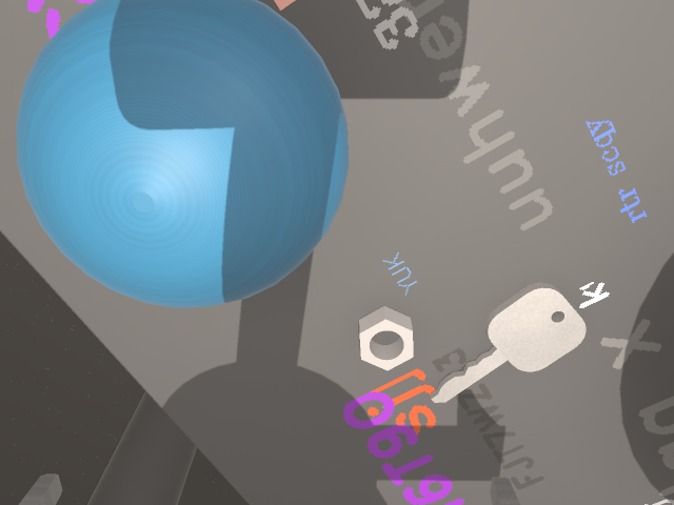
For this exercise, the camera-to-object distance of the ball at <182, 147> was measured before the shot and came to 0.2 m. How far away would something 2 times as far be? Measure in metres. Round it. 0.4
